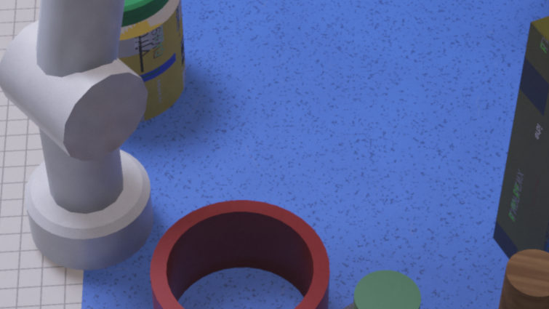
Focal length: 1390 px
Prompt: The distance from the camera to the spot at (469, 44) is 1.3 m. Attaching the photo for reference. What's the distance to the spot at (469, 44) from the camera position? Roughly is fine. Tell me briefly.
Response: The stated value is 1.3 m.

